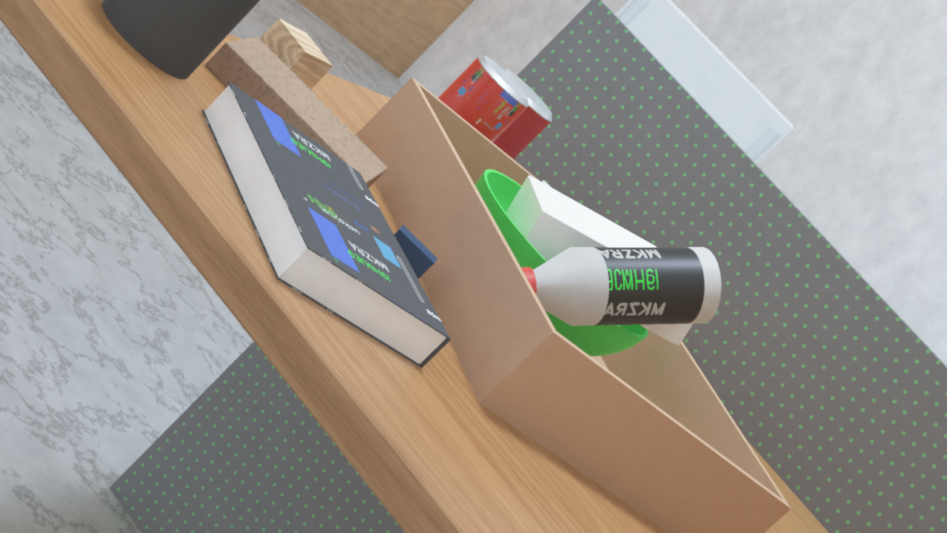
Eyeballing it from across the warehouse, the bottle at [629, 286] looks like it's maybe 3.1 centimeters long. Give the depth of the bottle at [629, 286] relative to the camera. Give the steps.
Physical size ≈ 15.6 cm
Edge pixels: (531, 286), (720, 286)
Apparent size = 720 - 531 = 189 px
Focal length ≈ 1770 px
Depth = focal length * physical size / apparent size = 1770 * 15.6 / 189 = 146.1 cm
